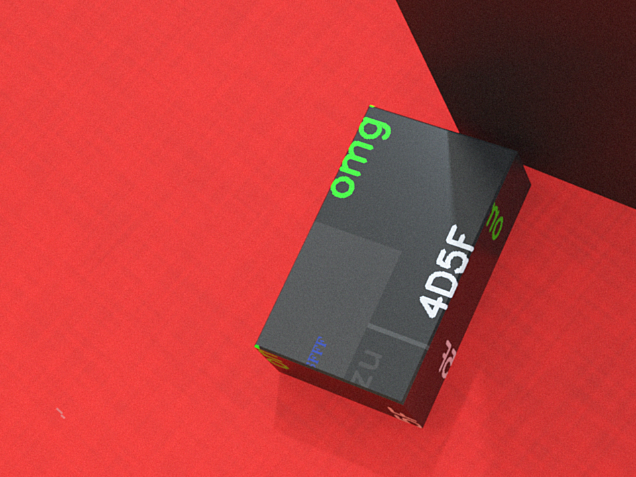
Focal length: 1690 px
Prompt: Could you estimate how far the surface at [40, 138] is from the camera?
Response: 66.3 centimeters

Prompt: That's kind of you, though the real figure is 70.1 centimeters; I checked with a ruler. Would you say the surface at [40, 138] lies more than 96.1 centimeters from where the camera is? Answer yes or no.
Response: no

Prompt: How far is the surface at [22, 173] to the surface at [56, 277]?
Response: 5.2 centimeters

